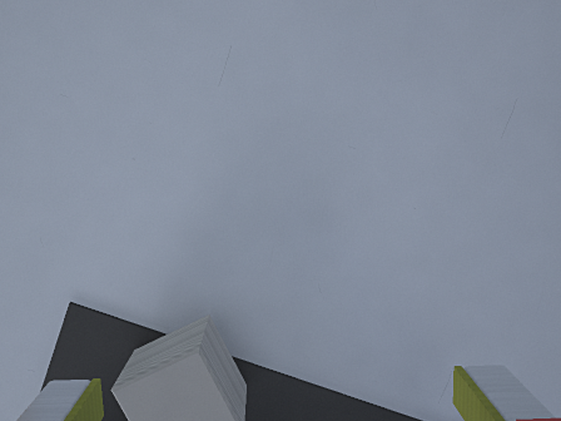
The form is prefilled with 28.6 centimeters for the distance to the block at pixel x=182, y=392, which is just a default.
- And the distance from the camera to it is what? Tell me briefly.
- Relative to the camera, the block at pixel x=182, y=392 sits at a depth of 24.1 centimeters.
